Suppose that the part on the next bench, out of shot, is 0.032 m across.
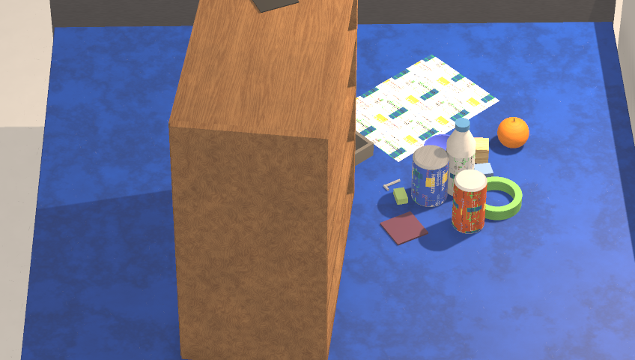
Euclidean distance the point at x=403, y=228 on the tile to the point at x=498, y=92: 0.5 m
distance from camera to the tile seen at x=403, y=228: 4.7 m
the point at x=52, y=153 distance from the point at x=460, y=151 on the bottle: 0.9 m
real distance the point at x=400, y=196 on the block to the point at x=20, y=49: 1.7 m
